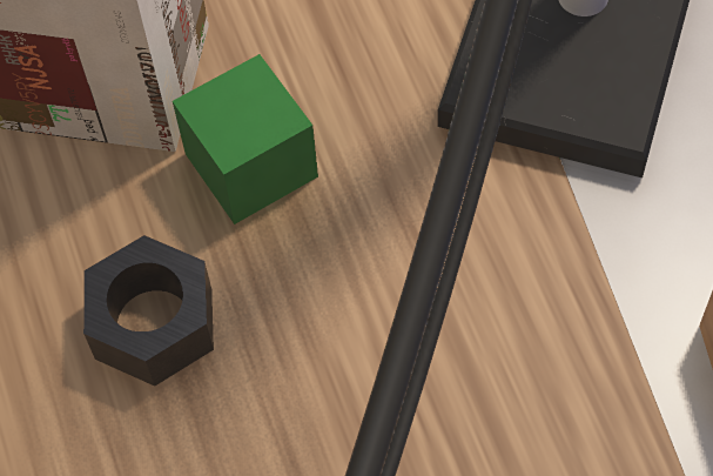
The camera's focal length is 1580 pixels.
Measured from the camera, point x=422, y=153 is 54.7 centimetres away.
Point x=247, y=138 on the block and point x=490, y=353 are 10.5 centimetres apart.
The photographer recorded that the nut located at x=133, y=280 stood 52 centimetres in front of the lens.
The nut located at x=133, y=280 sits 52 centimetres from the camera.
